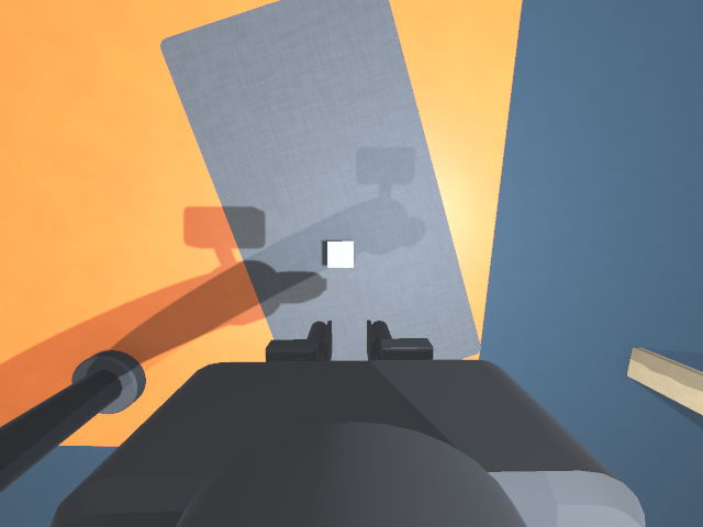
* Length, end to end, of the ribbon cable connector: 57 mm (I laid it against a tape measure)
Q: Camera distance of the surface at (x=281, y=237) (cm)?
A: The range from the camera to the surface at (x=281, y=237) is 38.1 cm.
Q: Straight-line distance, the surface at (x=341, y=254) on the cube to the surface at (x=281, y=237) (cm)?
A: The vector from the surface at (x=341, y=254) on the cube to the surface at (x=281, y=237) has a length of 9.3 cm.
